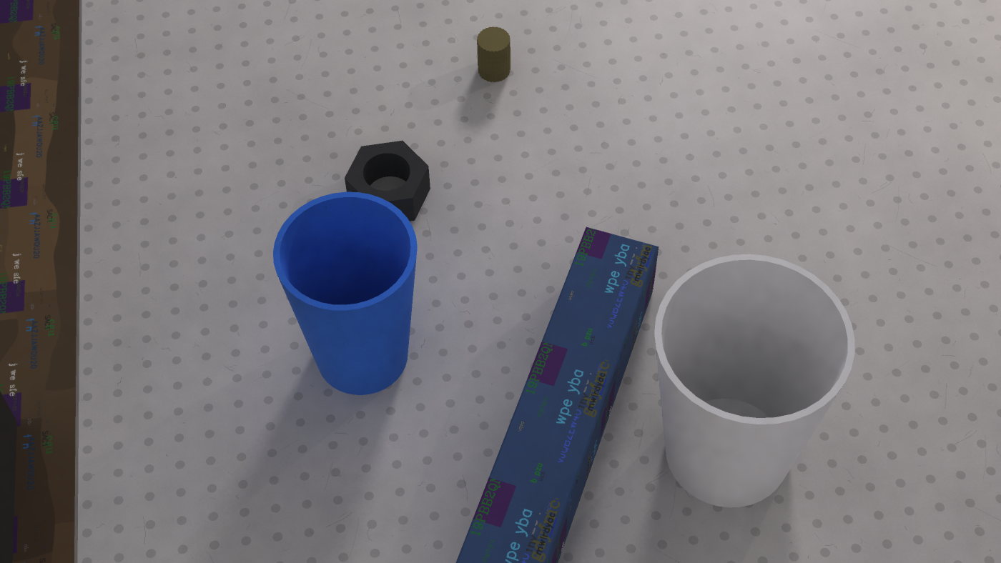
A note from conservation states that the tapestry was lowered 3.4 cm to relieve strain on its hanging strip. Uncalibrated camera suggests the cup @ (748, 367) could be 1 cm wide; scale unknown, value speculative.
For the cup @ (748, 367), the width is 8 cm.
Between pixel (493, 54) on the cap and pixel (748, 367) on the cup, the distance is 23.8 cm.
